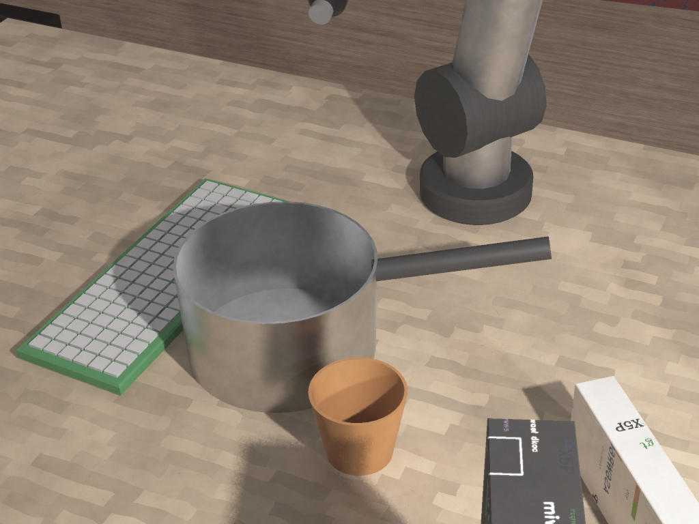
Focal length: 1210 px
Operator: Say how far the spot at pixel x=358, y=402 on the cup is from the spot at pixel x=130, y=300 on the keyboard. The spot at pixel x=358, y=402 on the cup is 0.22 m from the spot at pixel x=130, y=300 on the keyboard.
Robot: 0.22 m
